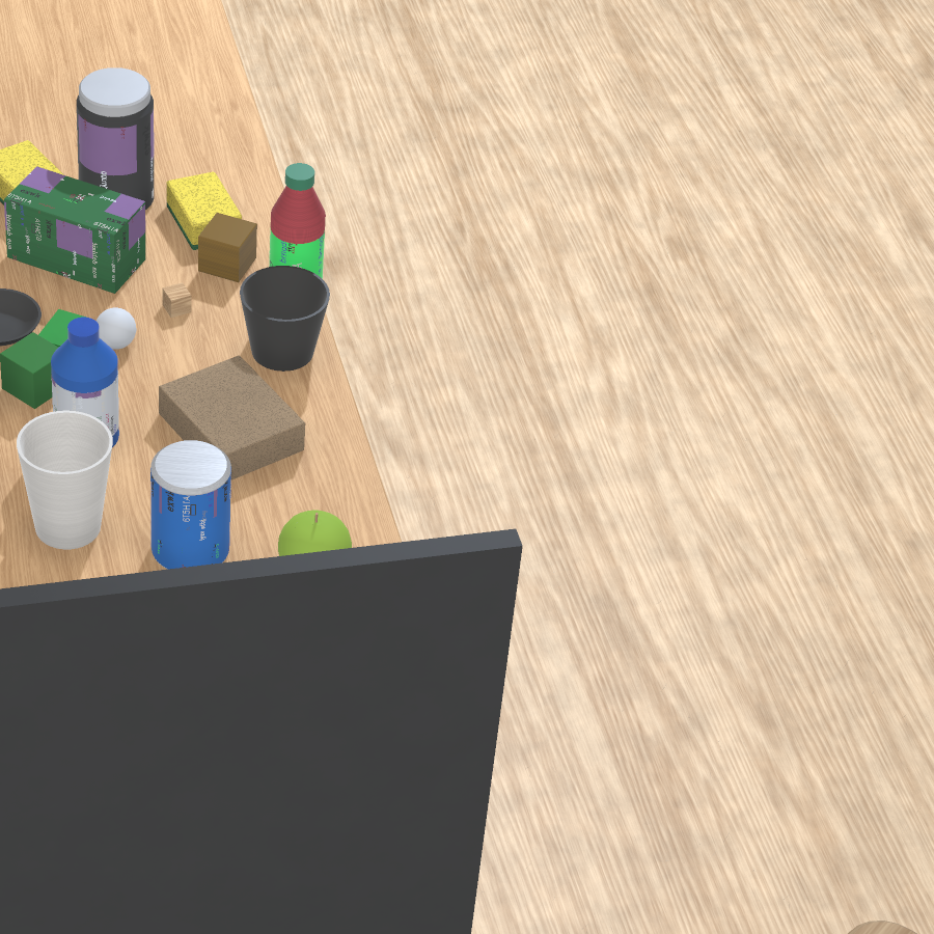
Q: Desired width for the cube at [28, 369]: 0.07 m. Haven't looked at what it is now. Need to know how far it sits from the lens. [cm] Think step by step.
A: Actual size ≈ 5.1 cm
Endpoints: (2, 366), (50, 372)
Size in pixels = √((50 − 2)² + (372 − 366)²) = 48 px
Focal length ≈ 2460 px
Distance = focal length × actual size / size in pixels = 2460 × 5.1 / 48 = 261.4 cm
